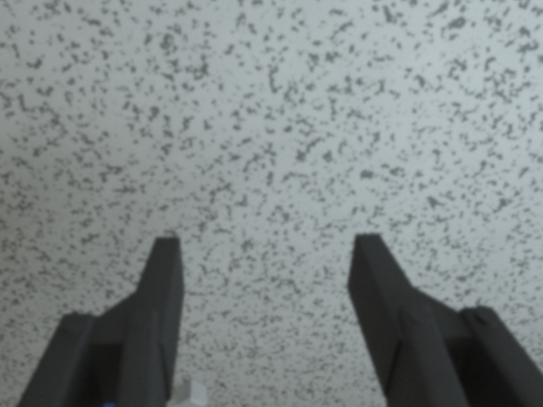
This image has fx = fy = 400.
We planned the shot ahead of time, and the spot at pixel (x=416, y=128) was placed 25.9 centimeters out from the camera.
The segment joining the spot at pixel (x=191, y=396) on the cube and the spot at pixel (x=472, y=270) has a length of 27.6 centimeters.
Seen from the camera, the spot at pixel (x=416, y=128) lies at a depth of 25.9 centimeters.
